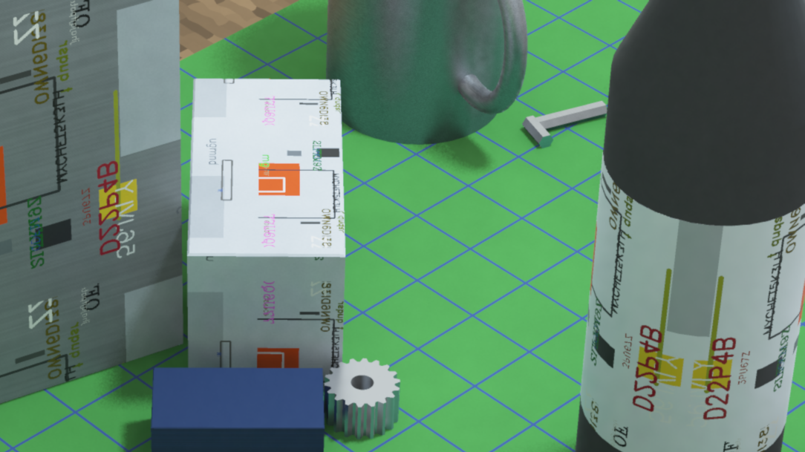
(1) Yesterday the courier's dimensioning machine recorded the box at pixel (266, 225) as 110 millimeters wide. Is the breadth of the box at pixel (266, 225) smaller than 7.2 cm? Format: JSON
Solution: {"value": false}
